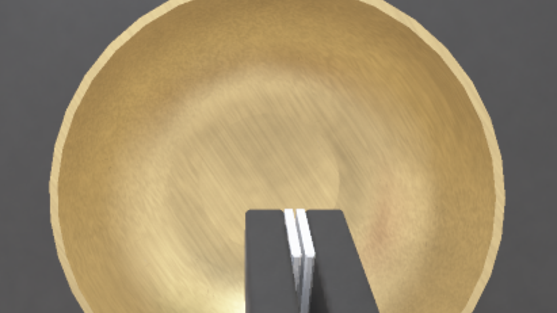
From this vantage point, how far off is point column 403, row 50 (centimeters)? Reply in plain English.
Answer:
17.2 cm from the camera.
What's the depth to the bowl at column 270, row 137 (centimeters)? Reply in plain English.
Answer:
Somewhere near 20.9 cm.
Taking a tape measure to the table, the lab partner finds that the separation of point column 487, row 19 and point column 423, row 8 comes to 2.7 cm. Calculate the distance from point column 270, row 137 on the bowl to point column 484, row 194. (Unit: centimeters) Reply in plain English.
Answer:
8.6 cm
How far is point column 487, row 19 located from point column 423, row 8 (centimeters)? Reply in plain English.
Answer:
I get 2.7 cm.
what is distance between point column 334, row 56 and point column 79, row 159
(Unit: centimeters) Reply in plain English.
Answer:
It comes to 10.7 cm.
